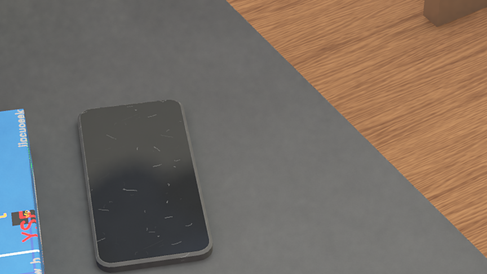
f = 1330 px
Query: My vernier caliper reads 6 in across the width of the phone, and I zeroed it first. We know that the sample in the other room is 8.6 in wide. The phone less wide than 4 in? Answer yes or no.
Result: No
